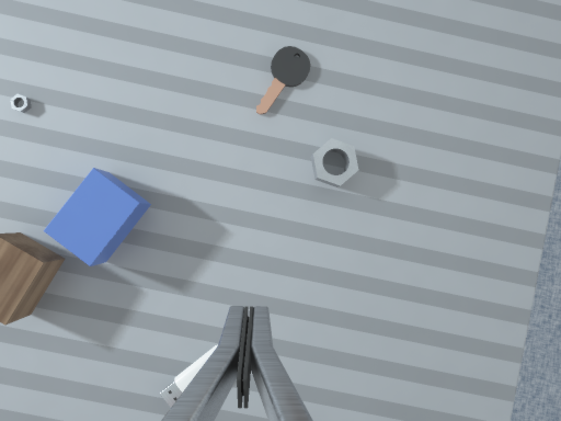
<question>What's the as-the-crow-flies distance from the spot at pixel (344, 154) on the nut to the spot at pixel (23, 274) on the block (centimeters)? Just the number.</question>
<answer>19.8</answer>
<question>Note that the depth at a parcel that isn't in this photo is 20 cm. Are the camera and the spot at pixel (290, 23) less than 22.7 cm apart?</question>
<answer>no</answer>
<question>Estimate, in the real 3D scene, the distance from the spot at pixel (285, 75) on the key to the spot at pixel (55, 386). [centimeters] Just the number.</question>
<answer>24</answer>
